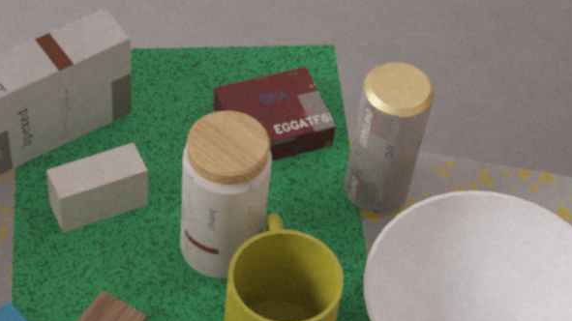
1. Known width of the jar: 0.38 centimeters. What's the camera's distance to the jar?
Around 93.6 centimeters.
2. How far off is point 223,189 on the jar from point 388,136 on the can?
Around 14.2 centimeters.
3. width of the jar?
Roughly 6.2 centimeters. The 0.38 centimeters figure must have the wrong number or unit.
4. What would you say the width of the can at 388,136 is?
Around 5.1 centimeters.
